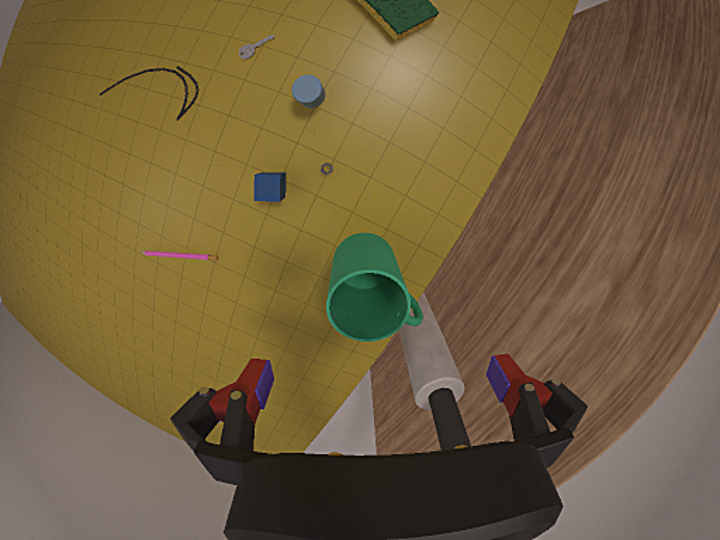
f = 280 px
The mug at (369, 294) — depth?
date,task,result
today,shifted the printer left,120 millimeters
The camera sees the mug at (369, 294) at a depth of 355 millimeters.
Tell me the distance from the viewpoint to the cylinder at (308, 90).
The depth of the cylinder at (308, 90) is 237 millimeters.
